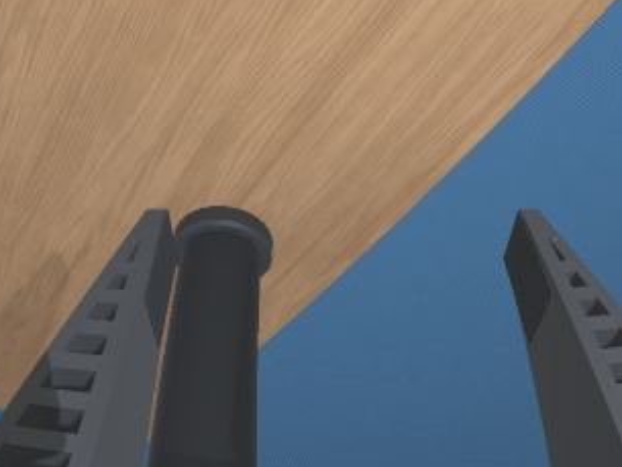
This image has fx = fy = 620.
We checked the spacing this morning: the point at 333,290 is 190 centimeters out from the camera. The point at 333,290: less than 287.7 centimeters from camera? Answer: yes
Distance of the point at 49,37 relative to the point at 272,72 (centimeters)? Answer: 16.3
